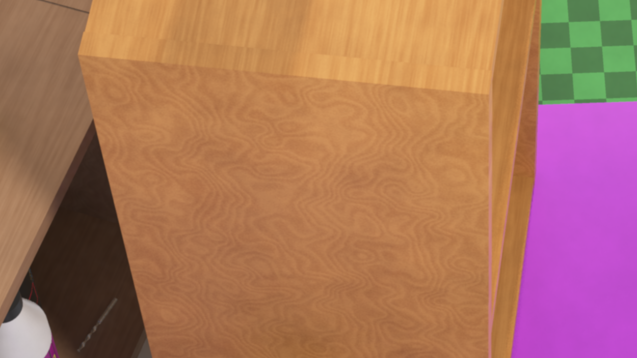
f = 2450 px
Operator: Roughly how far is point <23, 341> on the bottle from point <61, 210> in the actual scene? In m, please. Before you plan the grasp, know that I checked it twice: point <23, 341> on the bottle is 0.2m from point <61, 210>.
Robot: 0.2m
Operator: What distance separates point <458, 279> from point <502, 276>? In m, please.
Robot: about 0.4m
